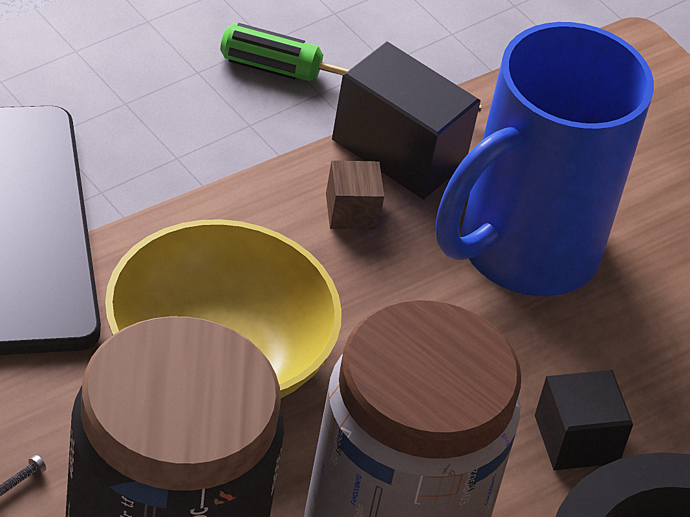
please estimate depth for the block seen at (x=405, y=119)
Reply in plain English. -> The camera depth at the block seen at (x=405, y=119) is 40.7 inches.
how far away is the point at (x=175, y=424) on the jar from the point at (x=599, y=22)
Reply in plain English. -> Straight-line distance, the point at (x=175, y=424) on the jar to the point at (x=599, y=22): 17.4 inches.
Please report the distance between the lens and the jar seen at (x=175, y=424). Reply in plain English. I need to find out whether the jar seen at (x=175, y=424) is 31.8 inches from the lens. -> Measured from the camera, the jar seen at (x=175, y=424) is 31.5 inches away.
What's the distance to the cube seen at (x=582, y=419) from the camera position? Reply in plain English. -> The camera sees the cube seen at (x=582, y=419) at a depth of 37.2 inches.
